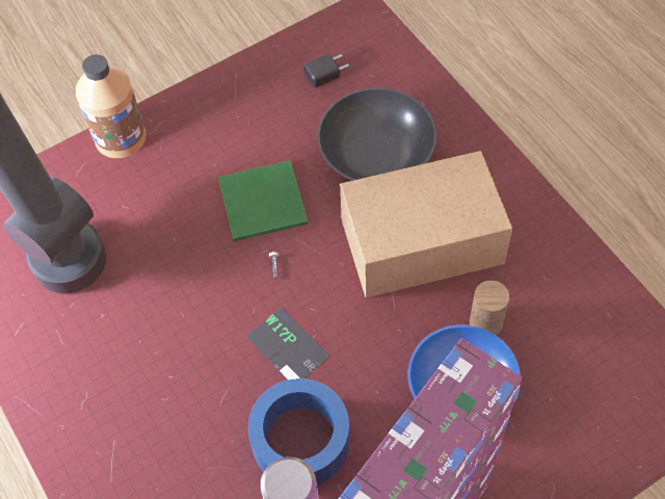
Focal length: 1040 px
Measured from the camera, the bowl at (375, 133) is 53 inches away.
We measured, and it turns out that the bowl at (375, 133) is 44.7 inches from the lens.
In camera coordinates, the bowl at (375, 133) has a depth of 44.7 inches.
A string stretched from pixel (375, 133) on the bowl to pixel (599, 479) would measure 17.1 inches.
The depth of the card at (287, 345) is 40 inches.
